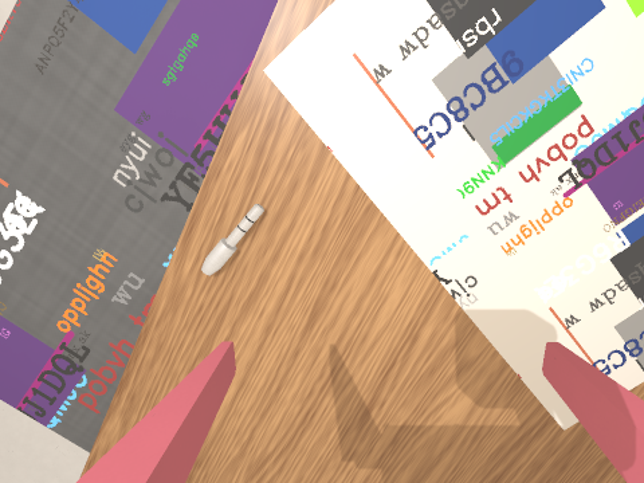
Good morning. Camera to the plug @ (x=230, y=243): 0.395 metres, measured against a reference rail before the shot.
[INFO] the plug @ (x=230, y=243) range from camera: 0.395 metres
